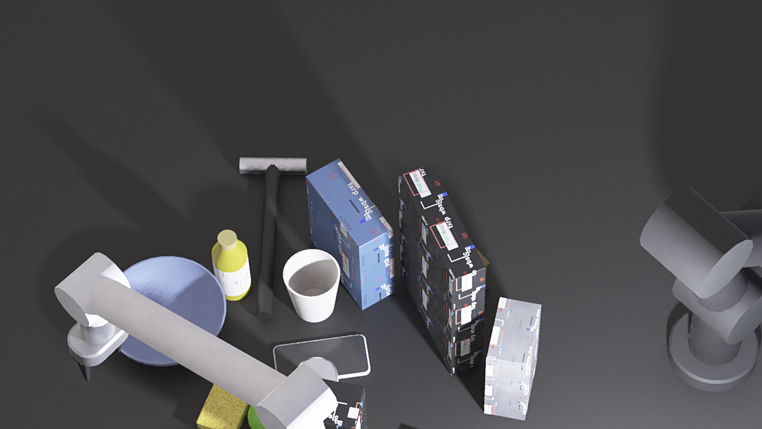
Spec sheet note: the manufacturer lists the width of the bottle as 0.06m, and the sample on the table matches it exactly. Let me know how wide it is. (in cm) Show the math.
True size = 6.0 cm, as given
Answer: 6.0 cm
